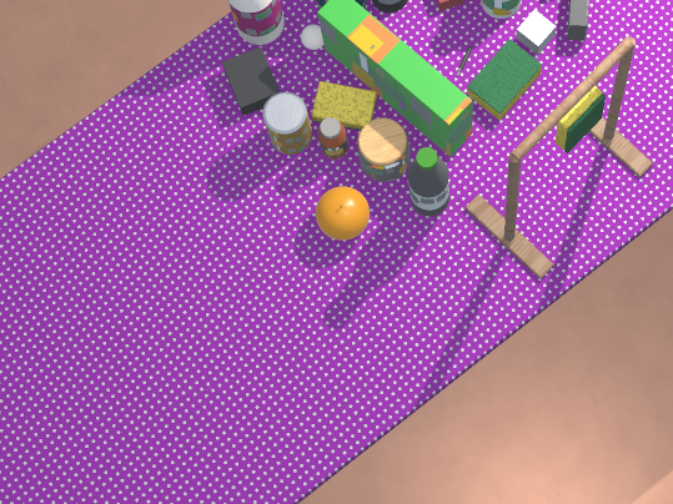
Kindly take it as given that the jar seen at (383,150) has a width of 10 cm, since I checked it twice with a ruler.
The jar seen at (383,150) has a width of 10 cm.
